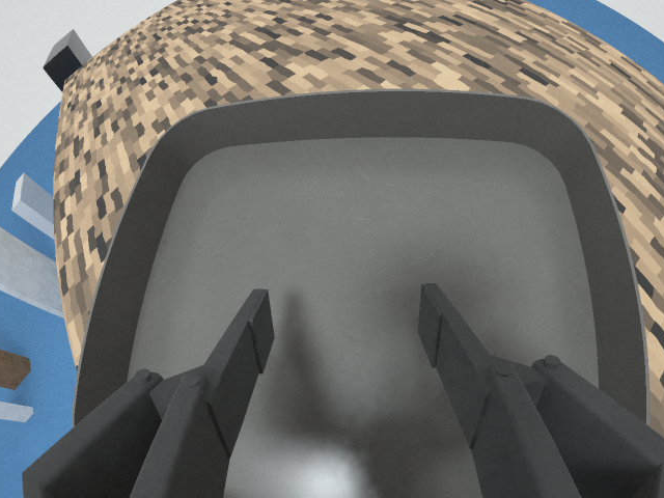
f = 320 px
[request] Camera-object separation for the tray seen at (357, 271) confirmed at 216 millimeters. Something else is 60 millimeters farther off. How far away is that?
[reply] 276 millimeters.
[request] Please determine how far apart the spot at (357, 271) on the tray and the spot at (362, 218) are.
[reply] 41 millimeters.
